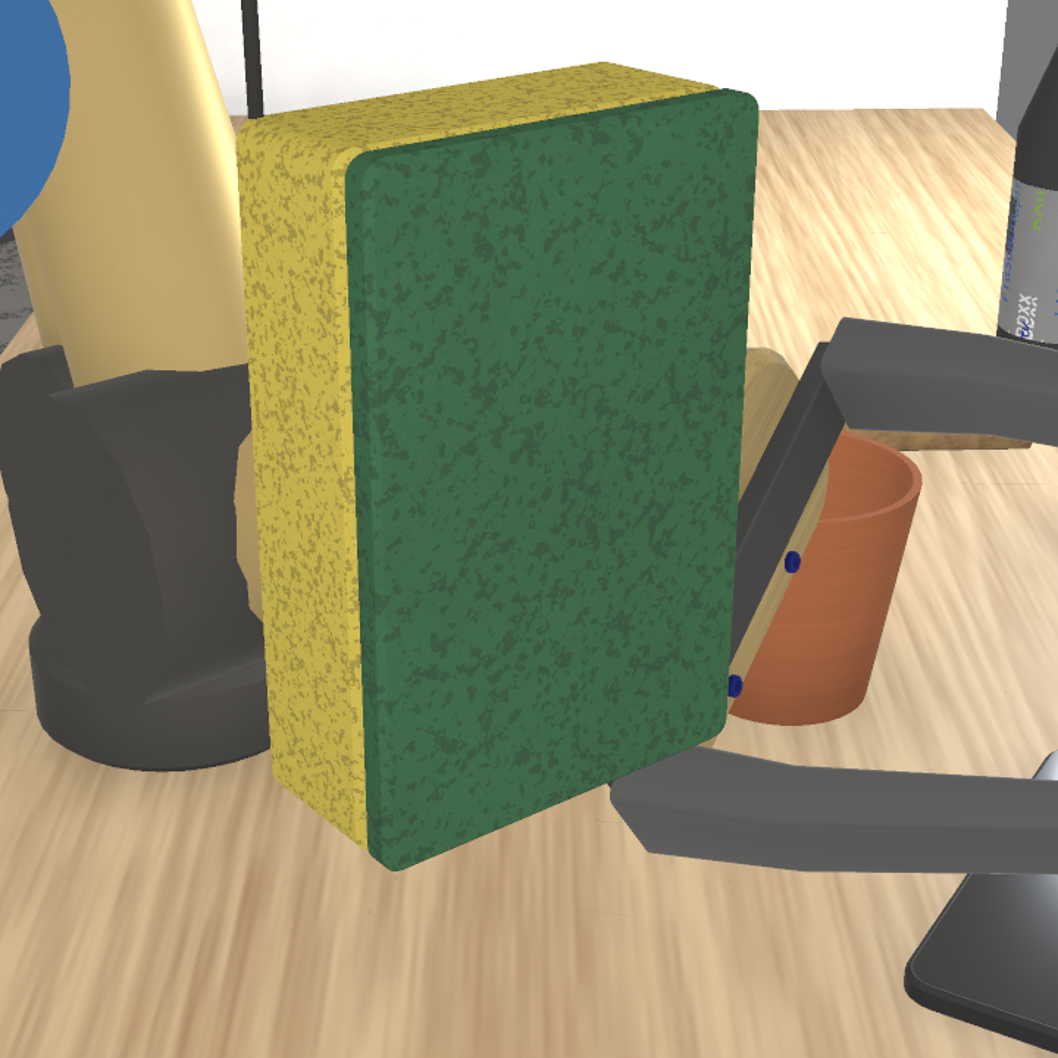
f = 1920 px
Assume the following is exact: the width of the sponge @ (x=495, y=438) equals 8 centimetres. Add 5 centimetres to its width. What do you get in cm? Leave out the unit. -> 13
